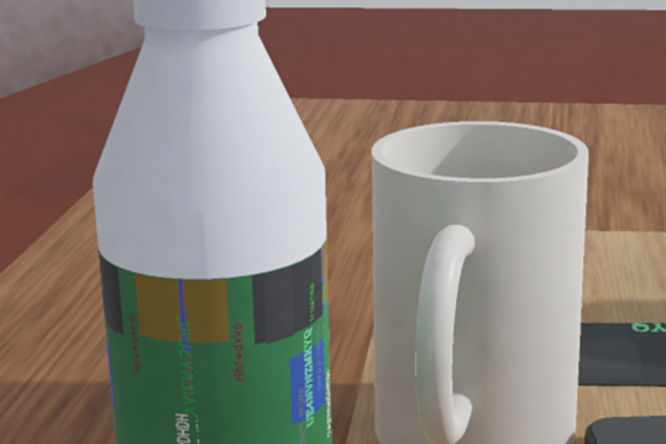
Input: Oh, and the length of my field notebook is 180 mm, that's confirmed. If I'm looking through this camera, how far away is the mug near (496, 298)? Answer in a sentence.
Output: The distance from the camera to the mug near (496, 298) is 400 mm.
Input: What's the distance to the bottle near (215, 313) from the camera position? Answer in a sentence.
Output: The camera sees the bottle near (215, 313) at a depth of 313 mm.
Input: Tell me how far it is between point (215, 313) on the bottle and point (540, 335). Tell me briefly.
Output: Straight-line distance, point (215, 313) on the bottle to point (540, 335): 131 mm.
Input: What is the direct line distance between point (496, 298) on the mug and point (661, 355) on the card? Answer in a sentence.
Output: A string stretched from point (496, 298) on the mug to point (661, 355) on the card would measure 124 mm.
